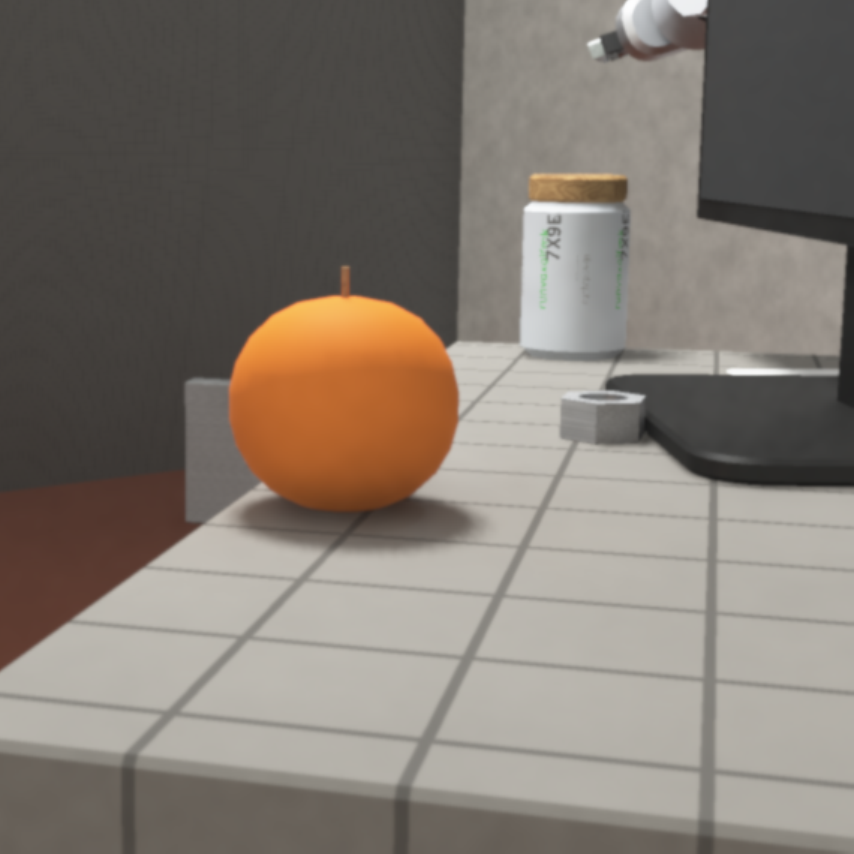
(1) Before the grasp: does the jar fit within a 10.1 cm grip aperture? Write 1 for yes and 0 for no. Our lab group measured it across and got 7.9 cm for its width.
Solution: 1
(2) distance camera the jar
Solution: Seen from the camera, the jar lies at a depth of 118.8 cm.
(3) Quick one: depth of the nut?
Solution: The depth at the nut is 86.1 cm.
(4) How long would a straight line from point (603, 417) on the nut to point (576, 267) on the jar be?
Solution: The direct distance between point (603, 417) on the nut and point (576, 267) on the jar works out to 34.9 cm.
